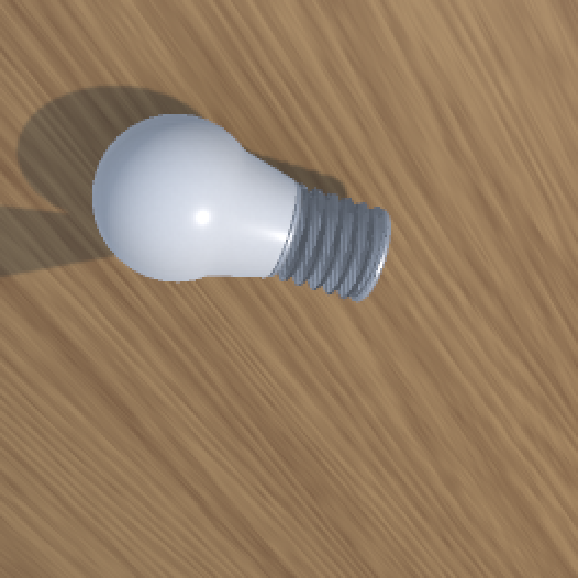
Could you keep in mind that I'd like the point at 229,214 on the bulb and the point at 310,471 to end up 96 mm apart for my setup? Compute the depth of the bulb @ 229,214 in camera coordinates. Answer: 173 mm.
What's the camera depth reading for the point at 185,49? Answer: 181 mm.
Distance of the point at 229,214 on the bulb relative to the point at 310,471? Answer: 88 mm.
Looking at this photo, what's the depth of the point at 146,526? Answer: 254 mm.
